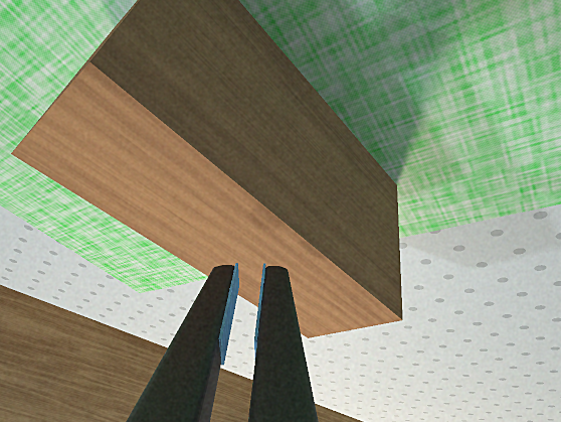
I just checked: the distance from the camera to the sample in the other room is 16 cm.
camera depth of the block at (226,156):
10 cm
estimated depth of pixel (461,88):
14 cm
